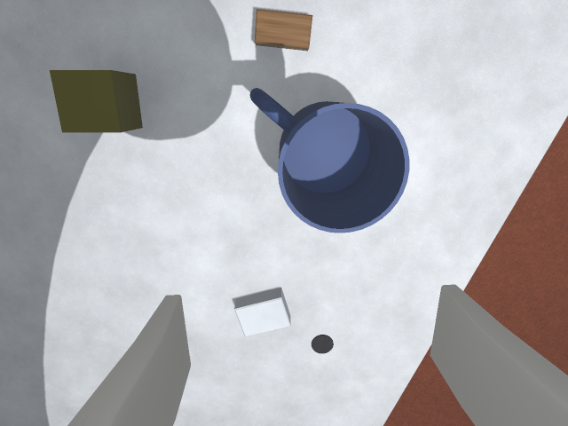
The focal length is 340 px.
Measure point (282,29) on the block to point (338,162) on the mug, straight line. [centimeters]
11.8
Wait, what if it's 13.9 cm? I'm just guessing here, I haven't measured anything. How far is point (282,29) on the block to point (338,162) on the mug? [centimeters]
11.8
